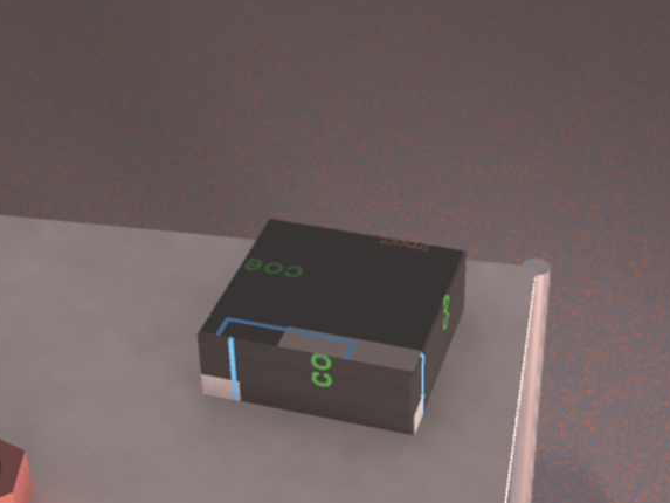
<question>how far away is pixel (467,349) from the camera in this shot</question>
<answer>approx. 51 centimeters</answer>
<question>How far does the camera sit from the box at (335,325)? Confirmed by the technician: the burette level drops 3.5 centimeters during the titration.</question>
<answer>approx. 47.8 centimeters</answer>
